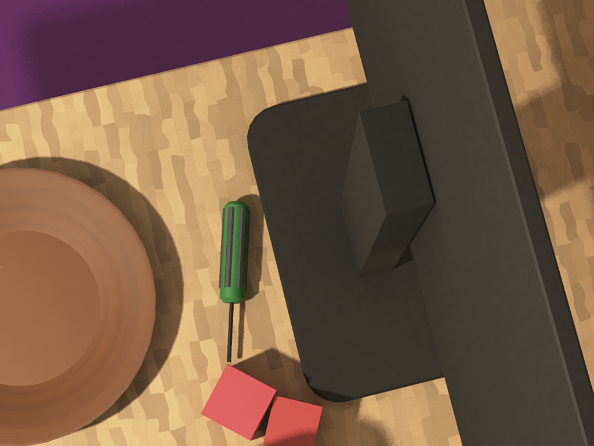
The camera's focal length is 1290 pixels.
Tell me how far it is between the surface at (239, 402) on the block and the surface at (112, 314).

4.5 in.

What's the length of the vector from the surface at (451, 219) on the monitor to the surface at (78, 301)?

15.1 in.

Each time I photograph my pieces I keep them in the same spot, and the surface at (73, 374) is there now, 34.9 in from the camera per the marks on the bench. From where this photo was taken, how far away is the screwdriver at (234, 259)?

35 in.

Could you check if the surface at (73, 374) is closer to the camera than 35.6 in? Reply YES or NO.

YES.

